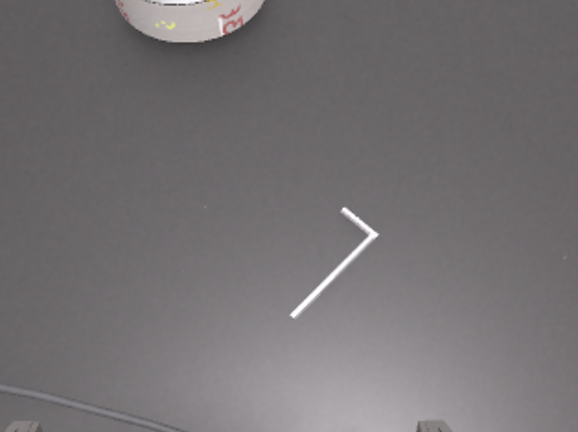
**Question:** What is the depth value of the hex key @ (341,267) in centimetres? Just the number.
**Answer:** 26.5

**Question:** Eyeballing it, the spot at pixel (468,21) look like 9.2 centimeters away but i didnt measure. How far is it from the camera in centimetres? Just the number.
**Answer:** 32.9

